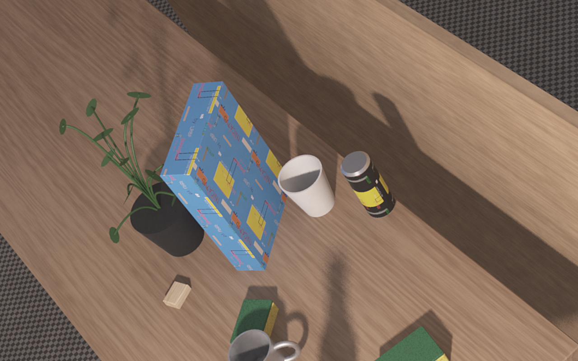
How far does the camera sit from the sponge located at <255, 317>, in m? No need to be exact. Maybe 2.2 metres.
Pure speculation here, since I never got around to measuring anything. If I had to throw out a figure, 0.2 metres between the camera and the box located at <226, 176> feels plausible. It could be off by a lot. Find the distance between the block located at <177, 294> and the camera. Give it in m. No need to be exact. About 2.3 metres from the camera.
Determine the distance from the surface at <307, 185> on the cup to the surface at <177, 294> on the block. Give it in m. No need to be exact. Close to 0.3 metres.
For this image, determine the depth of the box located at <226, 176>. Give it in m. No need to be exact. Roughly 2.2 metres from the viewpoint.
